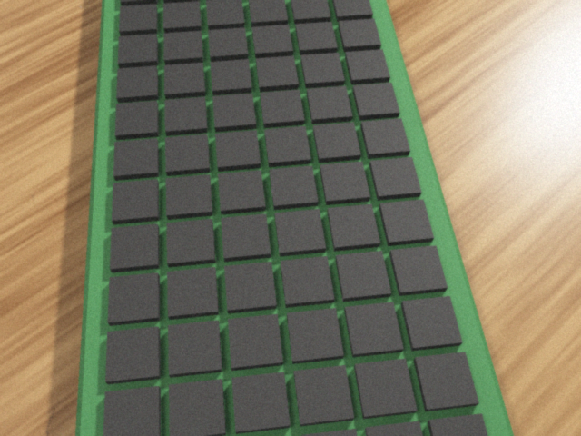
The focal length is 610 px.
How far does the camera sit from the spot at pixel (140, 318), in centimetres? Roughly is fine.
19cm.

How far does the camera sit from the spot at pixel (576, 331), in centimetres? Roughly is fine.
21cm.

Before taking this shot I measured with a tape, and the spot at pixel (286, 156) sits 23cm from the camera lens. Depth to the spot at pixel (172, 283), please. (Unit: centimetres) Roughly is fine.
20cm.

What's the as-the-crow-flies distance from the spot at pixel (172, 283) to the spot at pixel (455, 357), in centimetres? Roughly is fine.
9cm.

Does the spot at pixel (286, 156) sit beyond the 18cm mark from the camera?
Yes.

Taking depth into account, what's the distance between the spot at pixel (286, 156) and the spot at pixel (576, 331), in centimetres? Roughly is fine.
12cm.

